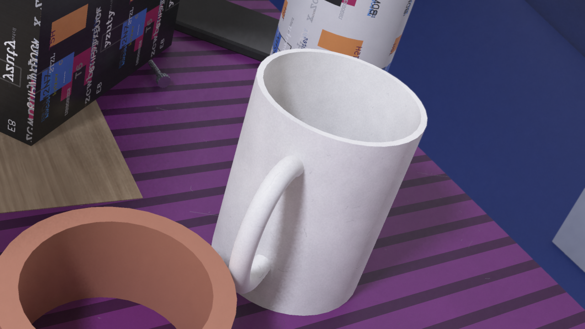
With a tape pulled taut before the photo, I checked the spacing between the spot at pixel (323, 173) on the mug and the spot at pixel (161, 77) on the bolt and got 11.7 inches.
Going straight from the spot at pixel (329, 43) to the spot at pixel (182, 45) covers 7.5 inches.
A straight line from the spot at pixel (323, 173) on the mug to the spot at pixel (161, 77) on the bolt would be 11.7 inches long.
